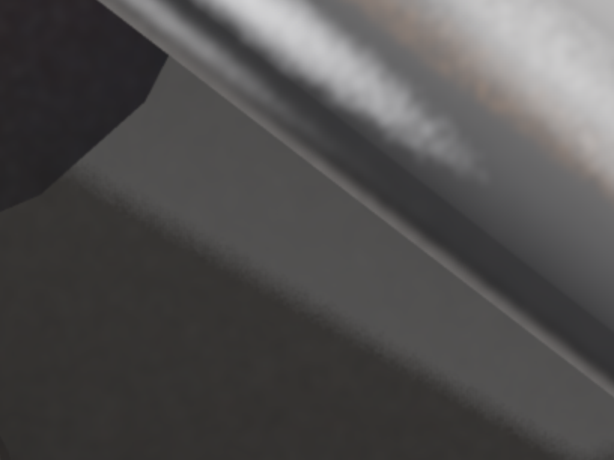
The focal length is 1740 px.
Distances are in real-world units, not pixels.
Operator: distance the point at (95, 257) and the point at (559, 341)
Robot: 0.323 m
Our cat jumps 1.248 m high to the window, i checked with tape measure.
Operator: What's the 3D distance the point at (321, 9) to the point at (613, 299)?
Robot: 0.045 m
